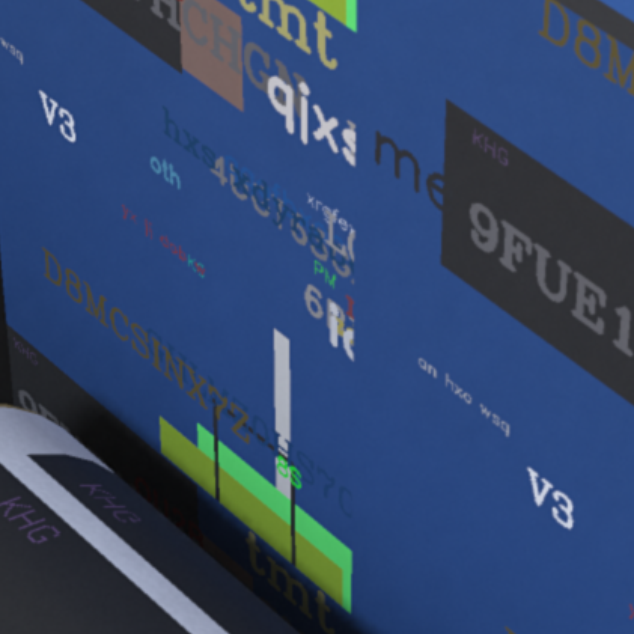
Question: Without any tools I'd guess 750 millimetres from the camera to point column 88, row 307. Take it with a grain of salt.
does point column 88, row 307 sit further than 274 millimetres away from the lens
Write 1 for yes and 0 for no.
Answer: 1

